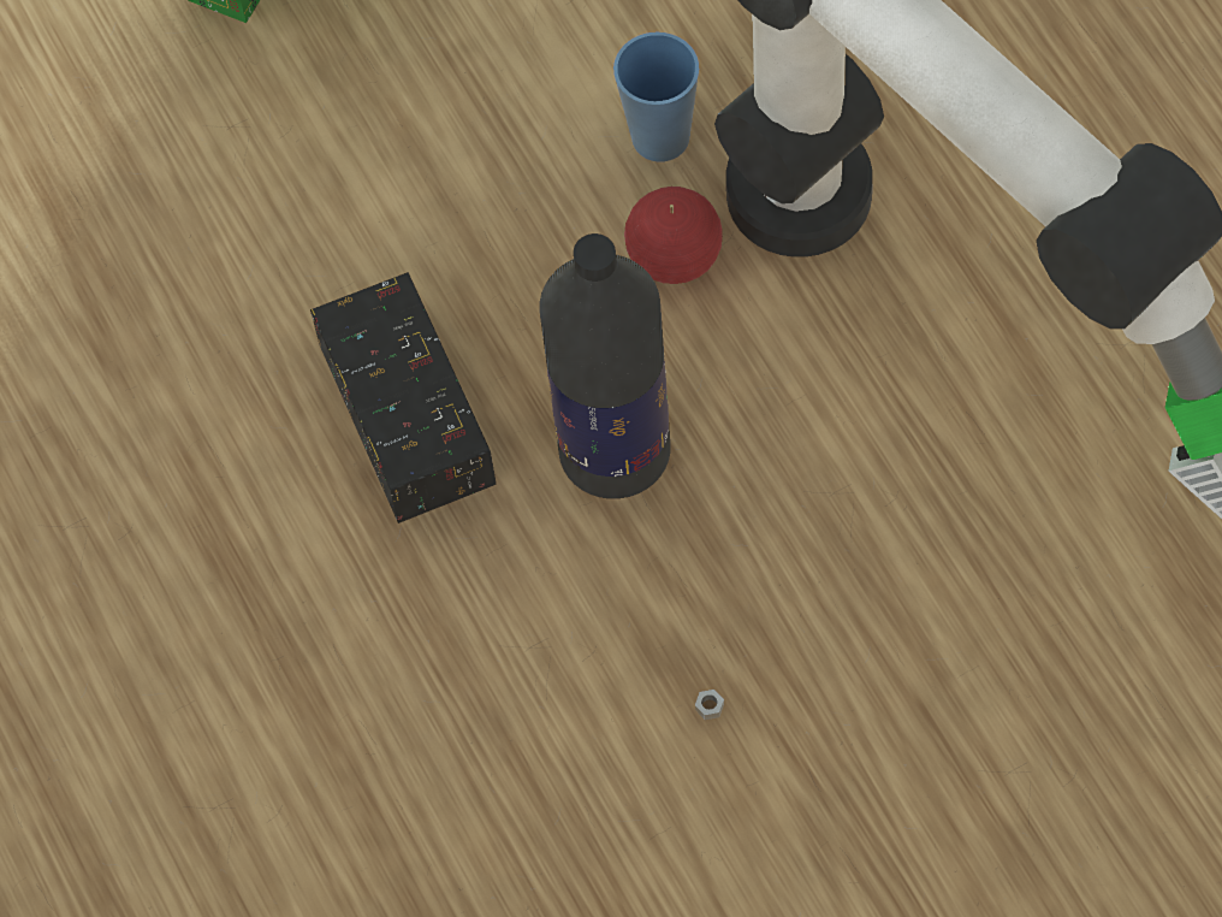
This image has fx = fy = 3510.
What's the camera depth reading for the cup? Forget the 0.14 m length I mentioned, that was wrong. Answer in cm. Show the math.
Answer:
Real span ≈ 10.7 cm
Edges: (656, 33), (656, 160)
Span in the image = 160 - 33 = 127 px
Distance = focal length × real span / span in the image = 3510 × 10.7 / 127 = 295.7 cm
